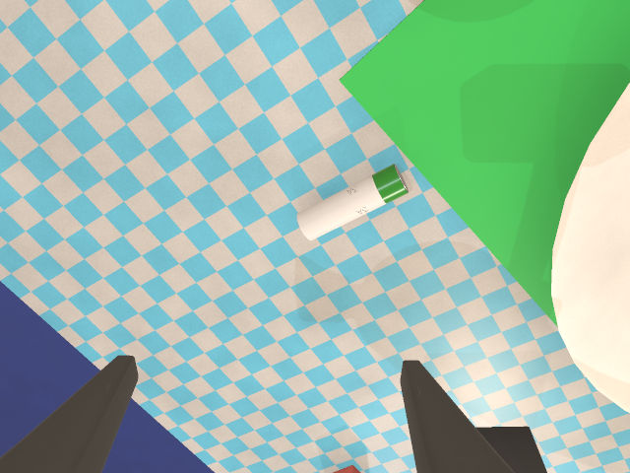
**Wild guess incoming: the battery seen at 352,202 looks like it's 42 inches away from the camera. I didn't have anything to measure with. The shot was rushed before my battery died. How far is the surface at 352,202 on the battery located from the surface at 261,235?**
2.1 inches.

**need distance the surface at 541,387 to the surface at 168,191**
9.2 inches.

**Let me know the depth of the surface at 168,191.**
9 inches.

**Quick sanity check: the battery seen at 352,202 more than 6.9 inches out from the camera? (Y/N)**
Y.

